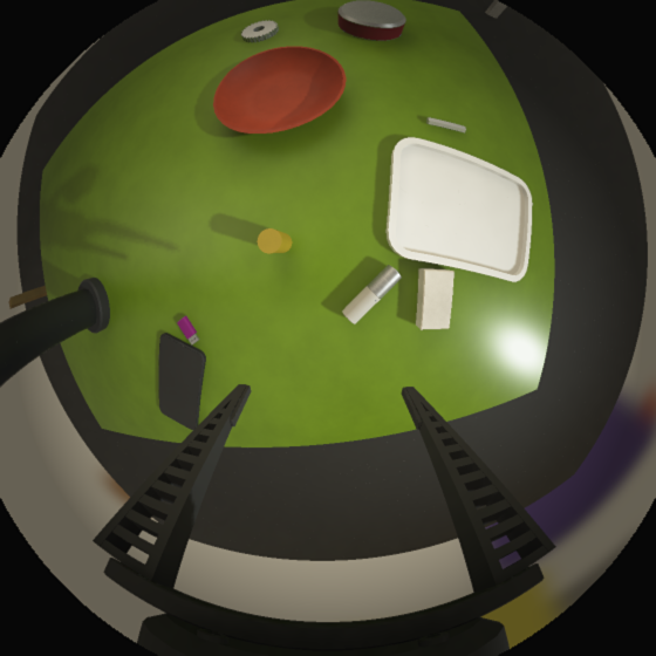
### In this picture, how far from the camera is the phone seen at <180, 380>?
262 mm.

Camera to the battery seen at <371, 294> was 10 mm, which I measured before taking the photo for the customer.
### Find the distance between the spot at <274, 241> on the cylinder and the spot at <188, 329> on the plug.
157 mm.

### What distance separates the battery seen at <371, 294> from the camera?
10 mm can't be right. It looks like about 210 mm.

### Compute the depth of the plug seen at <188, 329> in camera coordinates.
237 mm.

